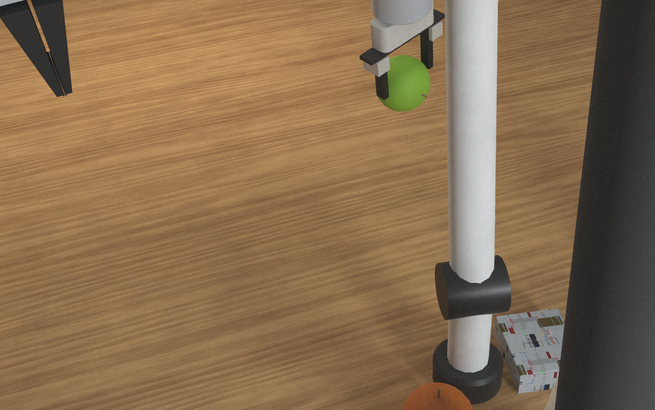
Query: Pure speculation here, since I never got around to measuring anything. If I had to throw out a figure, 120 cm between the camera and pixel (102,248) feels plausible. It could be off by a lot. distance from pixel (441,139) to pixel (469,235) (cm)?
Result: 55.2 cm
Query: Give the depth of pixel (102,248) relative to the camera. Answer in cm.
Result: 101 cm
